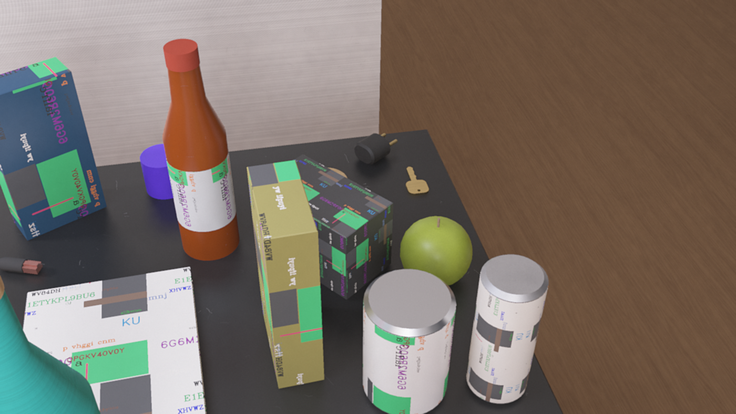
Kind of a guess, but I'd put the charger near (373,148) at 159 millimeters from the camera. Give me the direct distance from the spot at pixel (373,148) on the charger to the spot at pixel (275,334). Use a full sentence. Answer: The Euclidean distance from the spot at pixel (373,148) on the charger to the spot at pixel (275,334) measures 346 millimeters.
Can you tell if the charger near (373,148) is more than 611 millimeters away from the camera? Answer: Yep.
